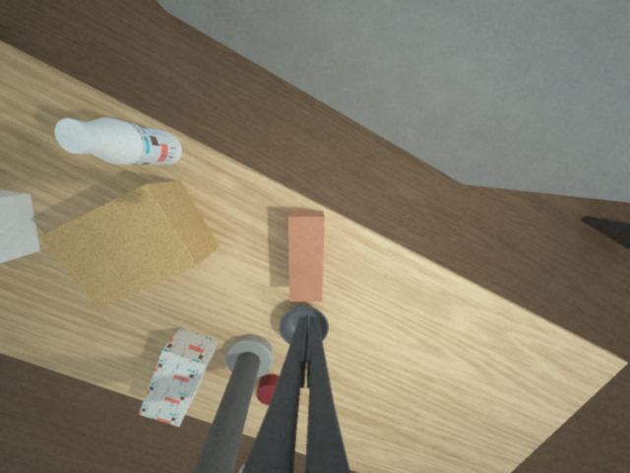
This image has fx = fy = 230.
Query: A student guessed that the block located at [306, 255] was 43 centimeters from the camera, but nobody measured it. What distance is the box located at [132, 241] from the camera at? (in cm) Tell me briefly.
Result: Seen from the camera, the box located at [132, 241] lies at a depth of 31 centimeters.
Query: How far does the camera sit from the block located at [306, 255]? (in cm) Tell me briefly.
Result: Relative to the camera, the block located at [306, 255] sits at a depth of 35 centimeters.
